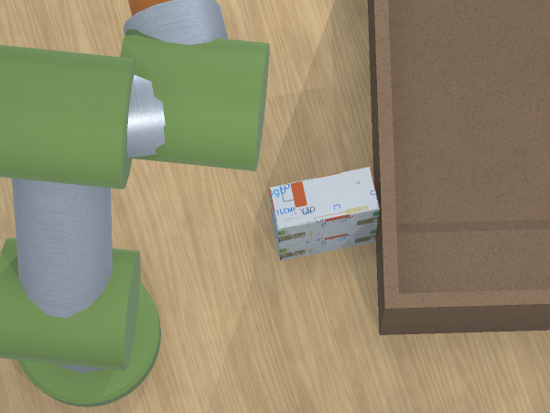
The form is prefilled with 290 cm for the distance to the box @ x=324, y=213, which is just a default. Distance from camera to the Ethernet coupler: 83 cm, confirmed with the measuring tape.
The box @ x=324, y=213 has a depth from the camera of 201 cm.
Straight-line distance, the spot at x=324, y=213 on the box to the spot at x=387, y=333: 19 cm.
